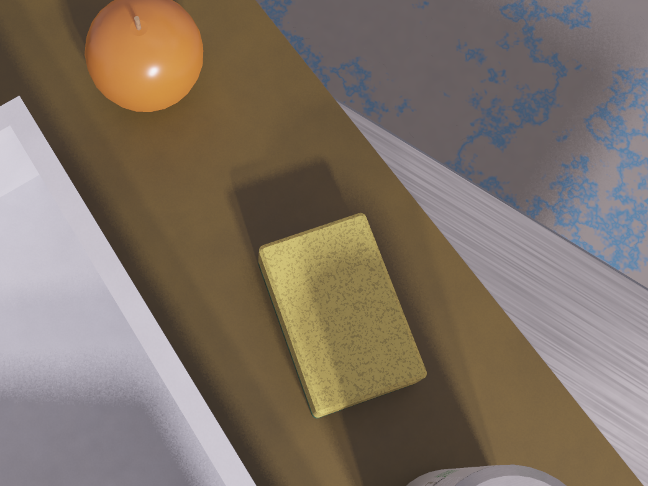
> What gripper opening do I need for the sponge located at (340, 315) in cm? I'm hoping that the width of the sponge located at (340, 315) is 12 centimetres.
about 5.8 centimetres
